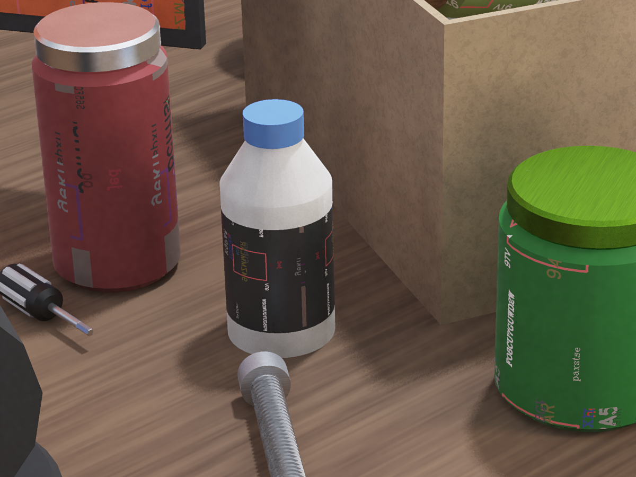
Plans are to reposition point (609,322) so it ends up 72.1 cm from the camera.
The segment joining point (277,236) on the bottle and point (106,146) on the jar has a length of 11.2 cm.
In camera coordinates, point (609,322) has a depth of 83.1 cm.
